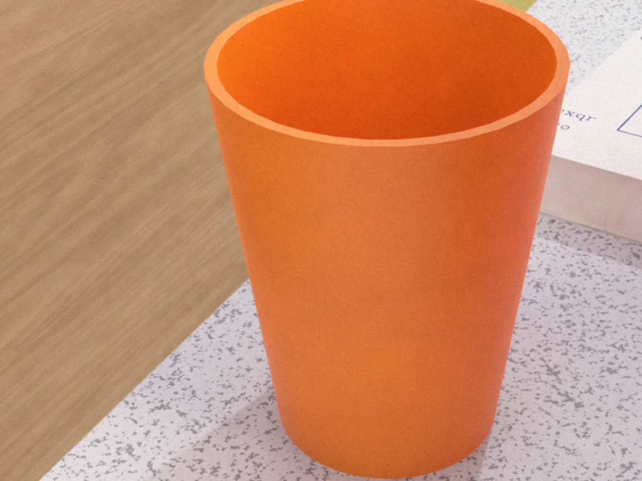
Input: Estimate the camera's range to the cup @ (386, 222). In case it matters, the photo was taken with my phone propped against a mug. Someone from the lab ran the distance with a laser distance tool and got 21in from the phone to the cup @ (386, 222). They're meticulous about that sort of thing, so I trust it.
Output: 21in
